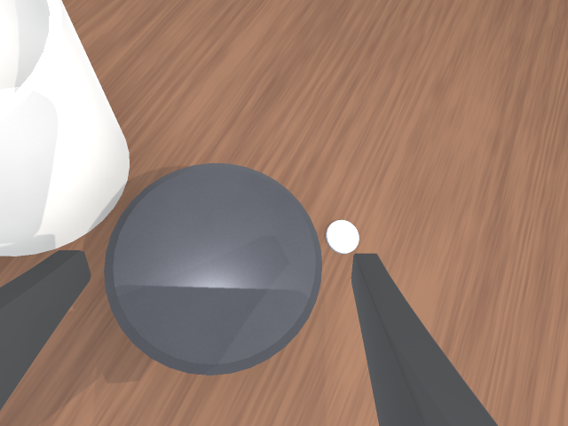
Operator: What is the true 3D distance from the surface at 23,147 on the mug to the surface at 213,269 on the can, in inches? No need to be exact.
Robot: Looks like 3 in.
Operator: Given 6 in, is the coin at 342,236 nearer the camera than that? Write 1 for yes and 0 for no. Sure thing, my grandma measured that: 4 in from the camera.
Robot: 1
